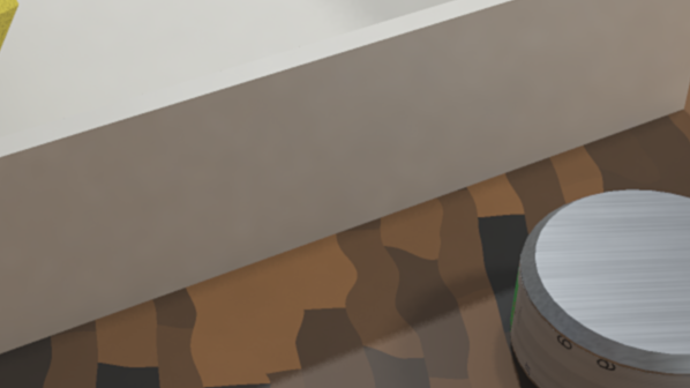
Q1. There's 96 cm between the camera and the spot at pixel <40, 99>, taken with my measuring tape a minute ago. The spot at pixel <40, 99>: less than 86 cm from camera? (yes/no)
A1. No.

